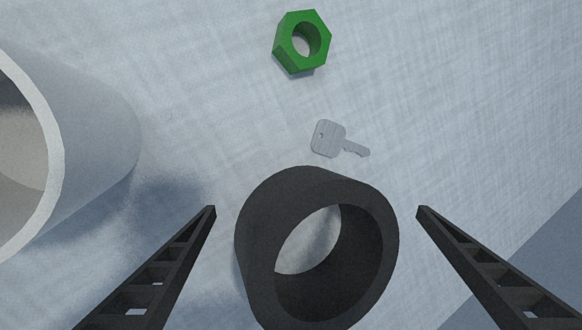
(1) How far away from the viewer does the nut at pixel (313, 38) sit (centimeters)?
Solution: 14.7 cm
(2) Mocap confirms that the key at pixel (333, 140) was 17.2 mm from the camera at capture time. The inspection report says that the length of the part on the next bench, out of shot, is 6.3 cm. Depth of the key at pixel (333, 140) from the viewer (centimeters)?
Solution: About 17.2 cm, going by the photo. Is 17.2 mm a typo?
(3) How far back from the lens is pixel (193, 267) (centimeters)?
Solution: 15.2 cm
